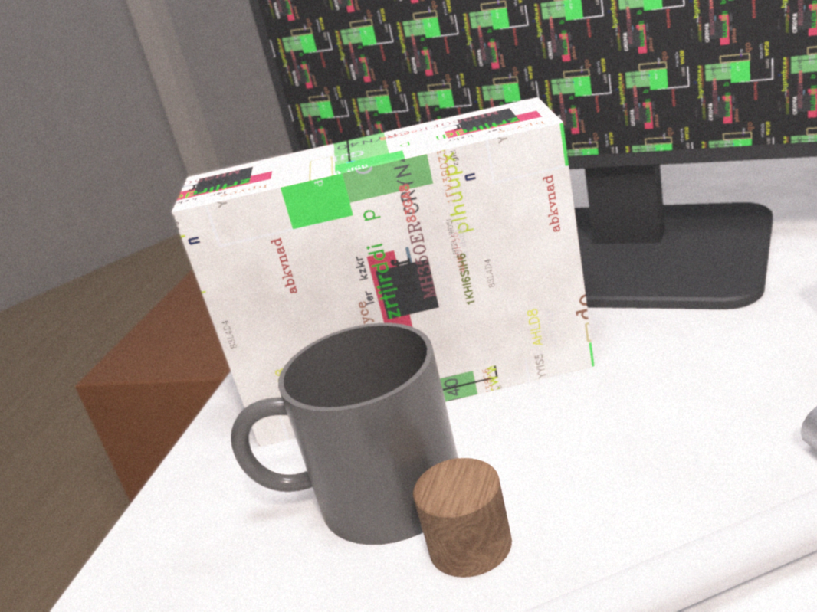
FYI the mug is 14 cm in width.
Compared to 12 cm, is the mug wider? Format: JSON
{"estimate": true}
